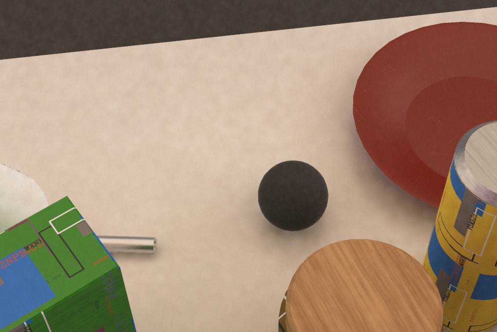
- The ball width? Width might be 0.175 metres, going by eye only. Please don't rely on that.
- 0.042 metres
